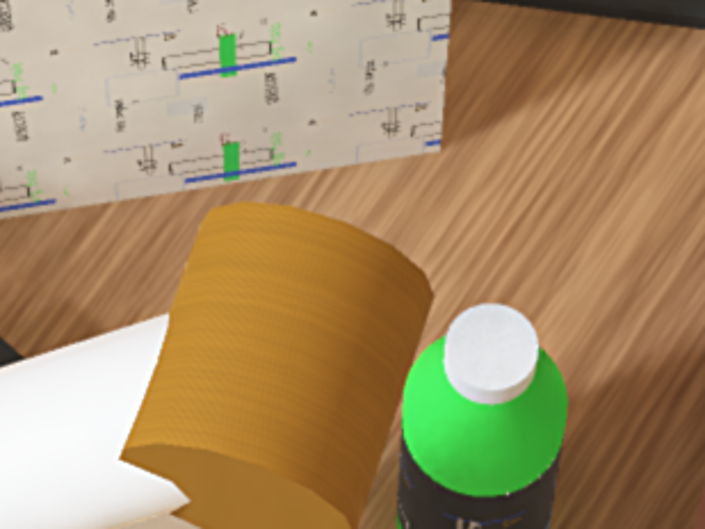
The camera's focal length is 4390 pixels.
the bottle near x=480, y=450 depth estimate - 145 cm
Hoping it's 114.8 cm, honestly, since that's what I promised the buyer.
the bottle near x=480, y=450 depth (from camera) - 145 cm
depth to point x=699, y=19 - 164.2 cm
